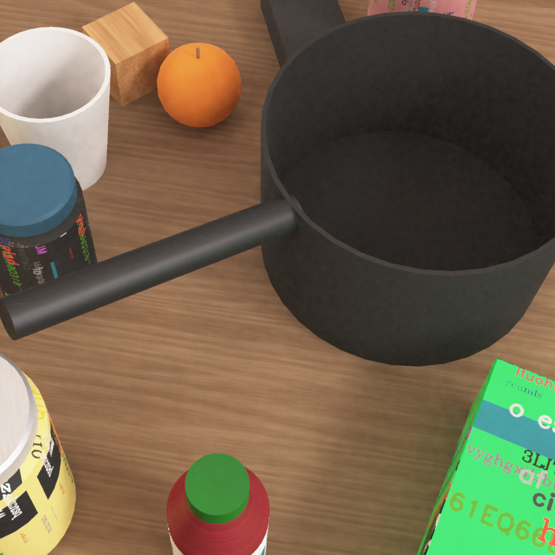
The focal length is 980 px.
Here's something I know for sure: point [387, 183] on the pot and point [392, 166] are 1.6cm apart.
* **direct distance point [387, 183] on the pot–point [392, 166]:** 1.6cm.
